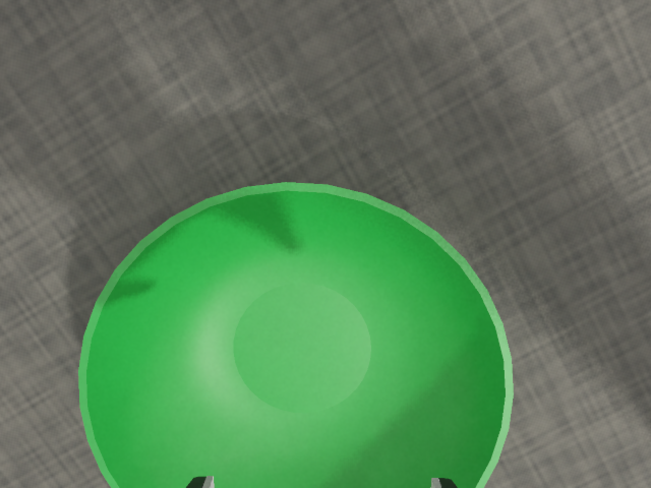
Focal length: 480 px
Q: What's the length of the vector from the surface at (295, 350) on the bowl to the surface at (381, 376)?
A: 4.4 cm
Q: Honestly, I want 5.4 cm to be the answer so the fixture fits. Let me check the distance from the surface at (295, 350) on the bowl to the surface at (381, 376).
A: 4.4 cm
